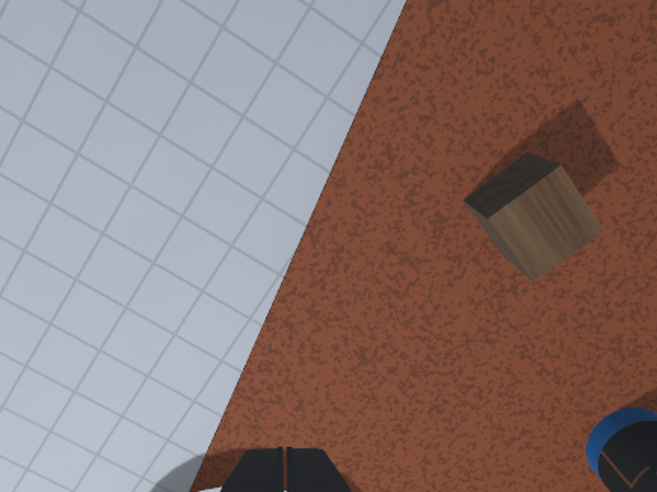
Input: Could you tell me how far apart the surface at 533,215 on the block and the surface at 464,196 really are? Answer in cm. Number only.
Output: 4.5
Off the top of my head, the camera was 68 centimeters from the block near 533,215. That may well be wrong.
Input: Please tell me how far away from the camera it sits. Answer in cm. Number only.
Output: 31.6
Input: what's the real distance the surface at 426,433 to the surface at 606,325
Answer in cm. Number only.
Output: 11.6
